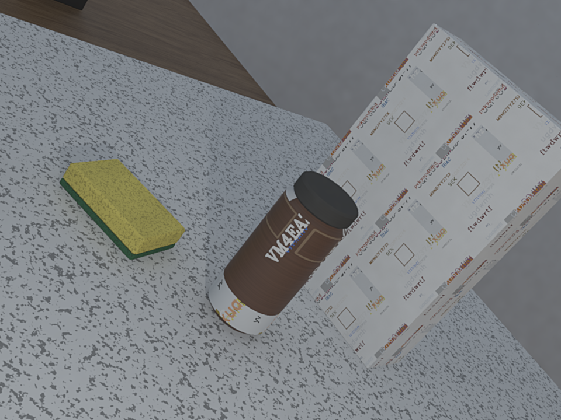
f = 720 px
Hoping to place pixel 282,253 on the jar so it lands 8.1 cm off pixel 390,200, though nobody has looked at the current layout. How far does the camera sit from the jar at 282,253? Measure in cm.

57.3 cm

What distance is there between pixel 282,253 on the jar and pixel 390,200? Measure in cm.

16.6 cm

